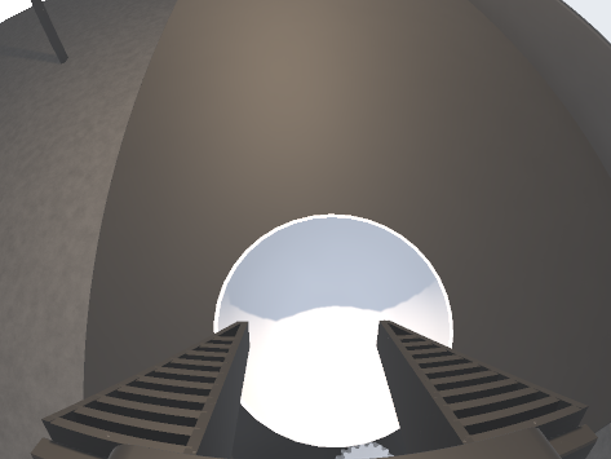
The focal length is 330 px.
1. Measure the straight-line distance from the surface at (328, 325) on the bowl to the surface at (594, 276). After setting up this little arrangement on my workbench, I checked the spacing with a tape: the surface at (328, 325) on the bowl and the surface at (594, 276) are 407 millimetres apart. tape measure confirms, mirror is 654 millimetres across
407 millimetres.
